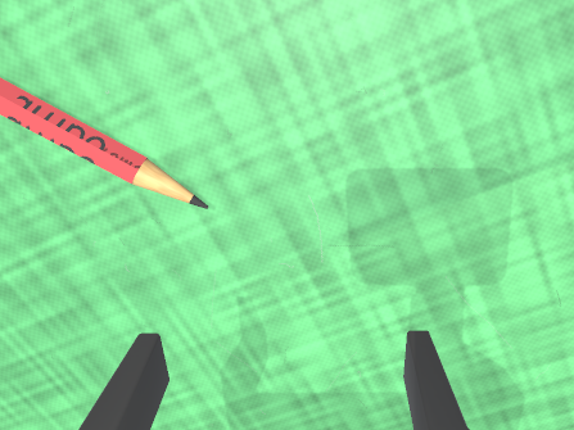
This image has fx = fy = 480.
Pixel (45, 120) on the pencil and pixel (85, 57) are 0.8 inches apart.
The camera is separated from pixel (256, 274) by 6.4 inches.
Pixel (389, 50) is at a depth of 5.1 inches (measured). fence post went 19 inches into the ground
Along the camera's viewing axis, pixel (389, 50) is 5.1 inches out.
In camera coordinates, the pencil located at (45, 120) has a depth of 5.4 inches.
